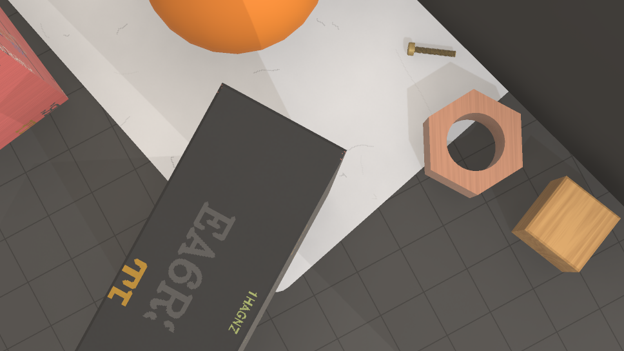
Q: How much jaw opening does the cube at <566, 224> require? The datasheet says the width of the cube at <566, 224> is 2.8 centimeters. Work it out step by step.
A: Real size = 2.8 cm (from the question)
There's nothing to calculate: the width is 2.8 cm.
